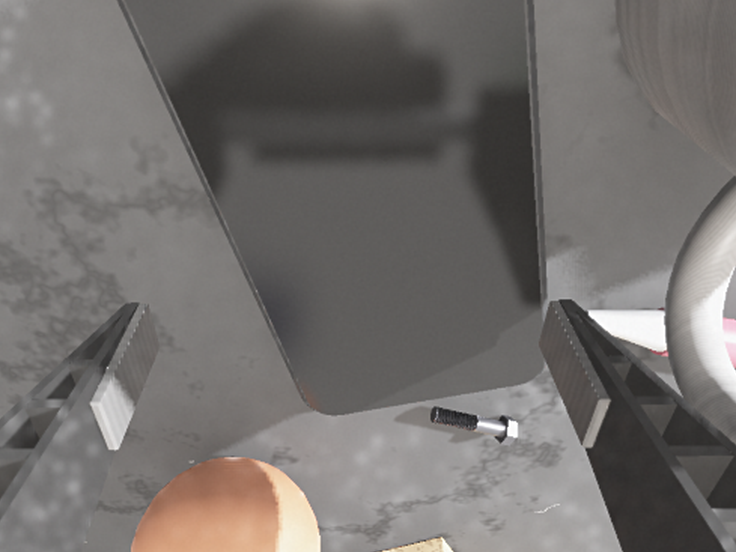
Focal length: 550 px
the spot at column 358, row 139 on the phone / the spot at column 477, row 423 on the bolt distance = 0.099 m
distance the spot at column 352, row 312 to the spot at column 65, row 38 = 0.083 m
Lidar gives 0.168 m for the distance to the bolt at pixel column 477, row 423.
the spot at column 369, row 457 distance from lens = 0.186 m
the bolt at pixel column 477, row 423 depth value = 0.168 m
